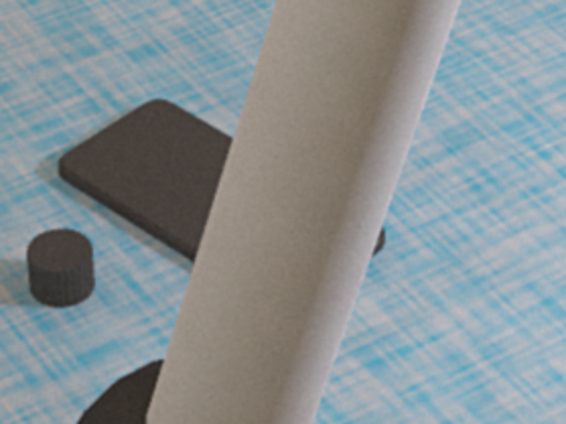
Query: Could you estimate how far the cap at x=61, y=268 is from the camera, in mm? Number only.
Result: 1020
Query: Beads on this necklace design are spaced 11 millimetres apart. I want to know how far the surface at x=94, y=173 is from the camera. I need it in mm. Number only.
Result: 1091
